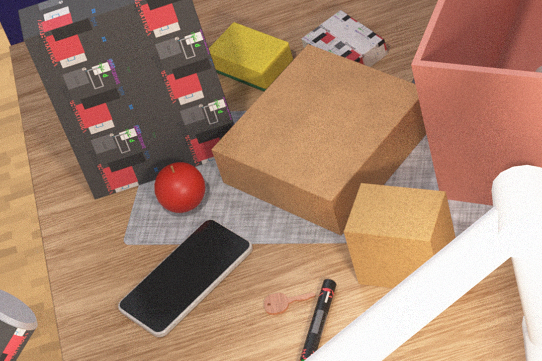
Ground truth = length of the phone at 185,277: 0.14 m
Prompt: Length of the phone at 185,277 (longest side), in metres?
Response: 0.14 m.

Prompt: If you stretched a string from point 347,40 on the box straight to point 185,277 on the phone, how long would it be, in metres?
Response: Roughly 0.34 m.

